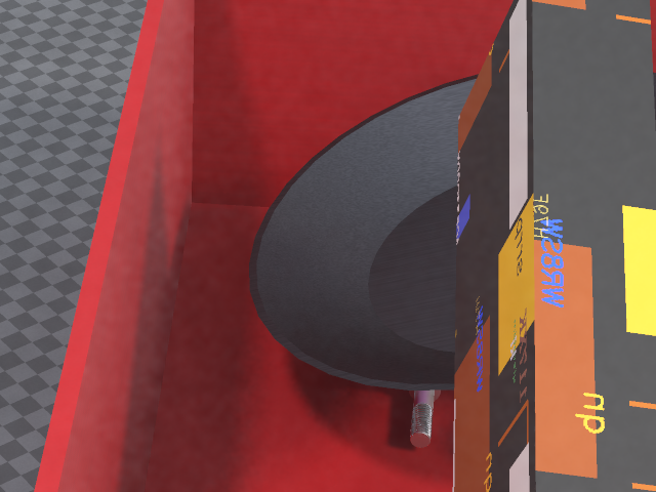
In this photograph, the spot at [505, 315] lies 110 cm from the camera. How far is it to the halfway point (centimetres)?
55

